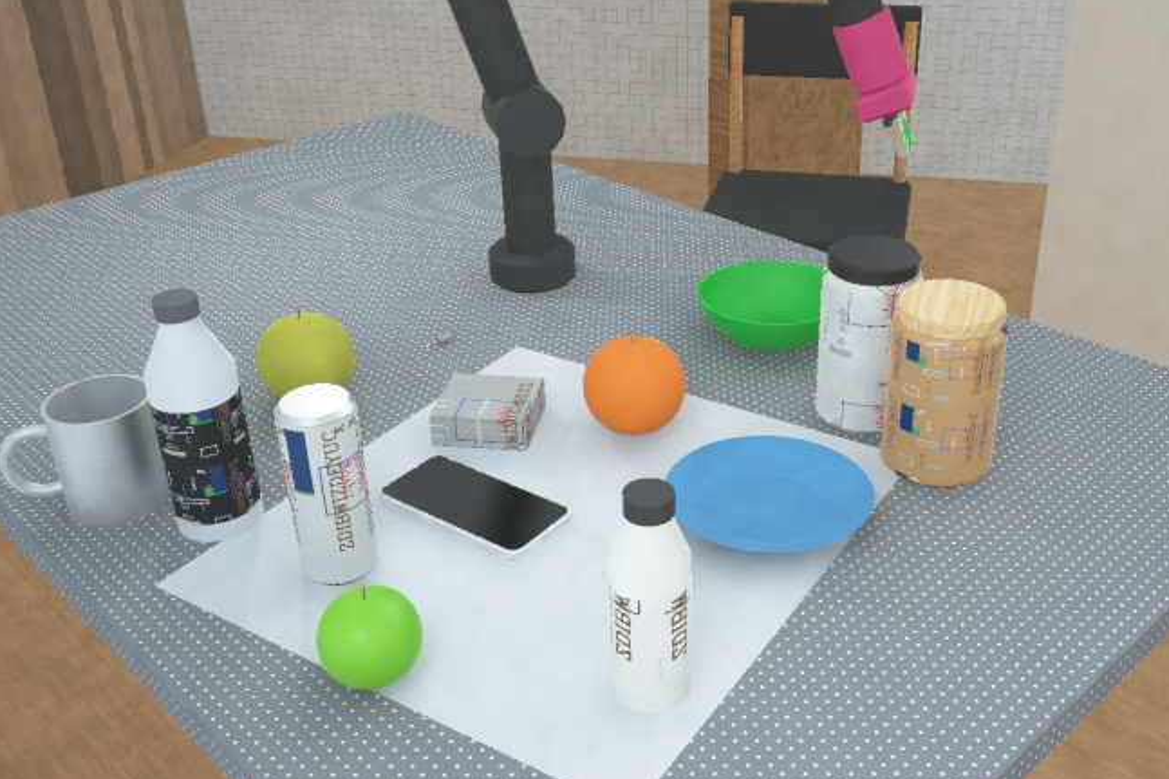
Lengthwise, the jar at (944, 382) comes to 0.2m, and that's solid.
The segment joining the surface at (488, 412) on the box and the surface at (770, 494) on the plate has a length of 0.31m.
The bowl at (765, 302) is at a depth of 1.57m.
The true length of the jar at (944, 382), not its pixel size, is 0.2m.
